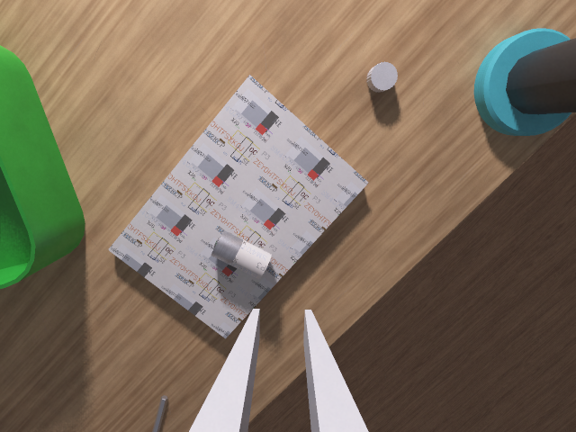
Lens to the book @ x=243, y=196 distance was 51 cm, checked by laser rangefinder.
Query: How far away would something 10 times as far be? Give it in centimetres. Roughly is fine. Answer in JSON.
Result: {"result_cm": 510}
